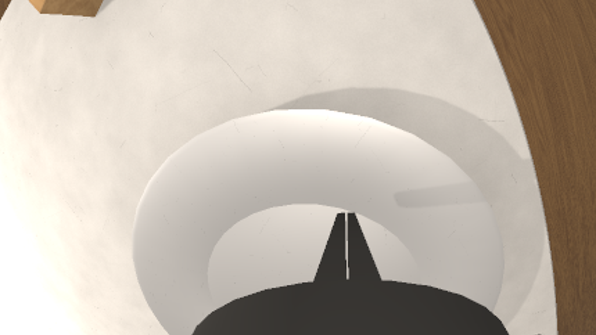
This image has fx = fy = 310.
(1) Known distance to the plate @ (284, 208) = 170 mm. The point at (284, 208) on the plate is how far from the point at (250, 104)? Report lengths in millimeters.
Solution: Straight line: 59 mm.
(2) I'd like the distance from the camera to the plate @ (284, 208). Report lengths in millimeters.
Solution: The depth is 170 mm.
